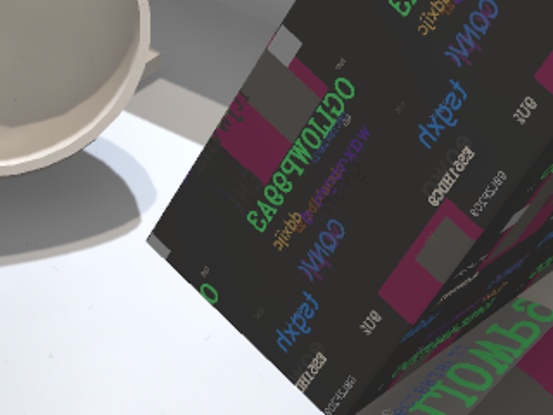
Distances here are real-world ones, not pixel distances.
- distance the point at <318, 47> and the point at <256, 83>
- 1.8 cm
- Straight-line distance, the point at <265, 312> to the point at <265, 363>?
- 14.7 cm
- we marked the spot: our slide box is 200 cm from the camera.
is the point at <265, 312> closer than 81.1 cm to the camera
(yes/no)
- Yes
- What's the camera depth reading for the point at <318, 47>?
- 49 cm
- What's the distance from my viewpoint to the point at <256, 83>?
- 50.1 cm
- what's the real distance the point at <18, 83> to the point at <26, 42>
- 1.4 cm
